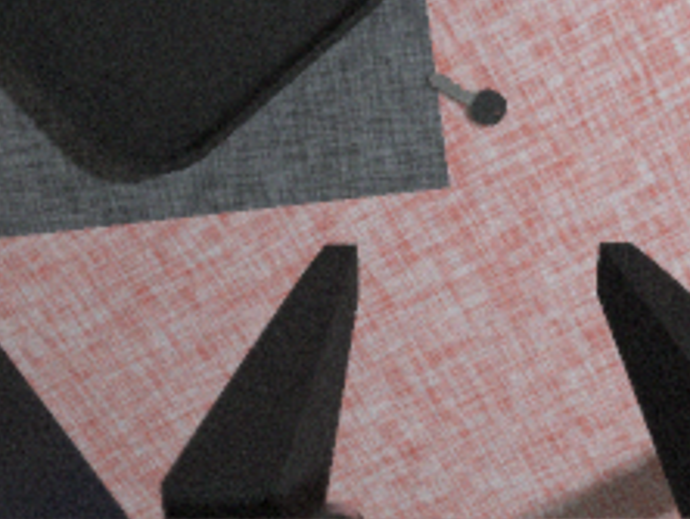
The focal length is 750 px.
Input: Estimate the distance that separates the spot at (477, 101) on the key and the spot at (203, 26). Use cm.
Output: 15.1 cm
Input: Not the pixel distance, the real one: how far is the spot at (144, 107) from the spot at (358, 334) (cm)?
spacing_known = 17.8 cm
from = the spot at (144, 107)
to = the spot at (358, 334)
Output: 17.8 cm
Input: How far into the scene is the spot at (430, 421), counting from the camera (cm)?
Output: 47.7 cm
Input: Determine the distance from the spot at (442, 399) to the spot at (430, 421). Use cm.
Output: 1.7 cm
